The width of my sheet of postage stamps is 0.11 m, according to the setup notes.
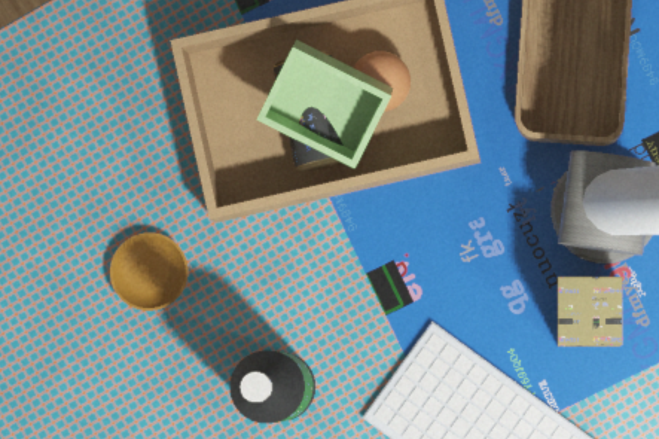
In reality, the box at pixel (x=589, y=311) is 0.07 m wide.
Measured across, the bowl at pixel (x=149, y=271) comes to 0.08 m.
